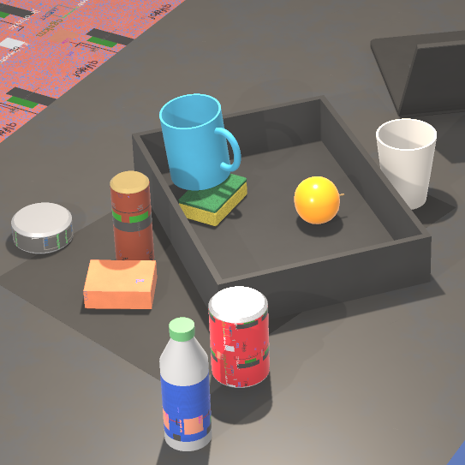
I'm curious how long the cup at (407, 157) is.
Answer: 11 cm
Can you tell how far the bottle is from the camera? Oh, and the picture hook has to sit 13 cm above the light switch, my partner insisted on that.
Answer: 224 cm
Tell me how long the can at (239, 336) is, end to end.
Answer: 13 cm
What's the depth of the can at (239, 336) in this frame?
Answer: 234 cm
